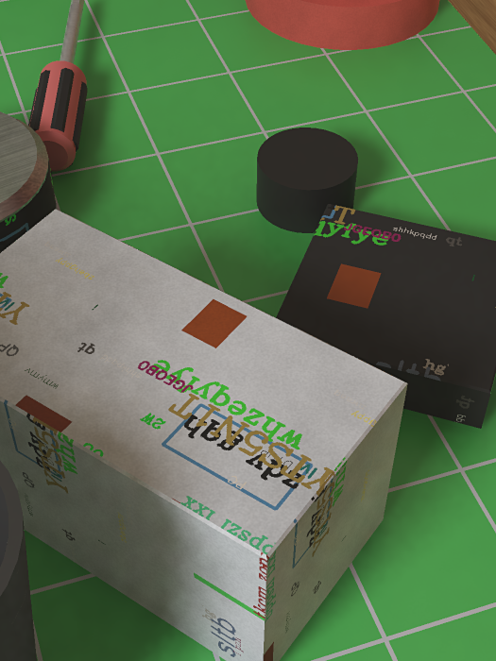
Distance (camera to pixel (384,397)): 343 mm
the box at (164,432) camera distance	333 mm
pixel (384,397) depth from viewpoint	343 mm
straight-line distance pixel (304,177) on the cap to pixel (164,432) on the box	206 mm
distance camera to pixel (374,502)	381 mm
